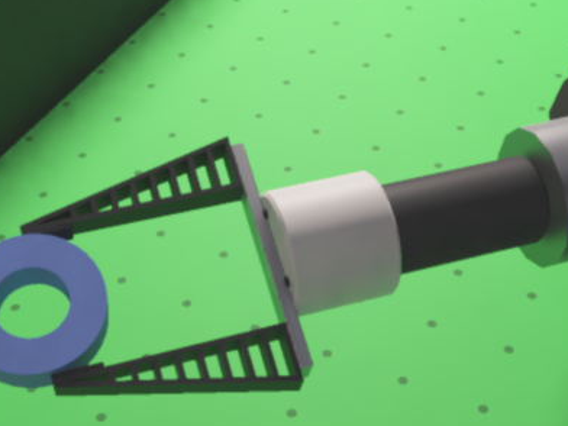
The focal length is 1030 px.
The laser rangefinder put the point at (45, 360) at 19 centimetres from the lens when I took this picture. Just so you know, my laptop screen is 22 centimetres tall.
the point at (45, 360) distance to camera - 19 centimetres
